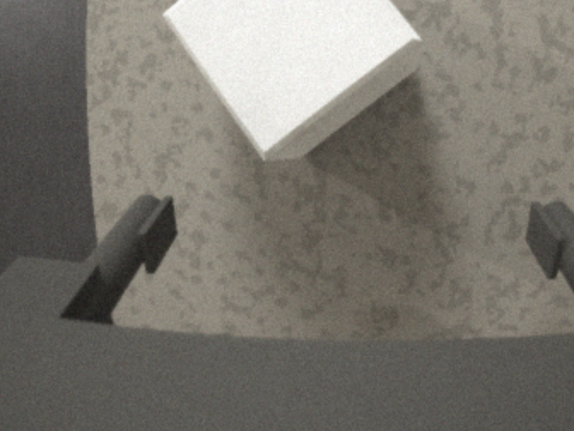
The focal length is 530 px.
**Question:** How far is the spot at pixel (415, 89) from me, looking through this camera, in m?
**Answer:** 0.151

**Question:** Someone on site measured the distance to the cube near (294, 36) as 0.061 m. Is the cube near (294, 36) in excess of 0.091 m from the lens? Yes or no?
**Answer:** no

